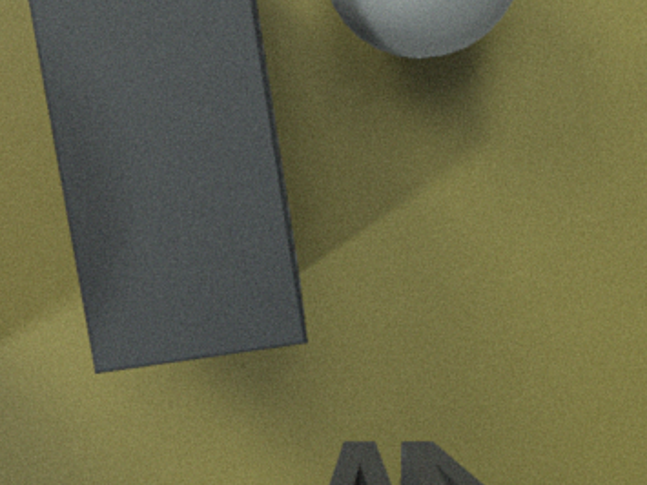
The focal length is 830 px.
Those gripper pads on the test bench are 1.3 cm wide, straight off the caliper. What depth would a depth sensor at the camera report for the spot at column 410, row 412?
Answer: 22.1 cm.
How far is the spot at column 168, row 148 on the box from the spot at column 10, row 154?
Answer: 7.3 cm.
